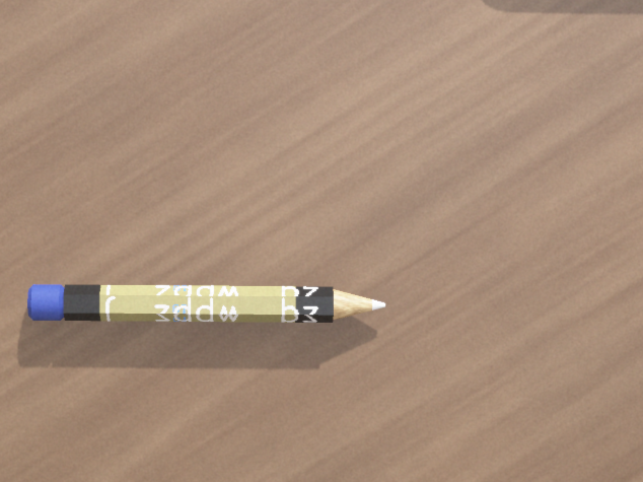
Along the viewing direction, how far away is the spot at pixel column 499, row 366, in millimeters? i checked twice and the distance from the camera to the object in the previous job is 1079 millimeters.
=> It's 464 millimeters away.
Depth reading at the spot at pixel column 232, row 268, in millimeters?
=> I'd estimate 461 millimeters.
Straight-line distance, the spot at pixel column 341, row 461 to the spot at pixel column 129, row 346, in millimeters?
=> They're about 60 millimeters apart.
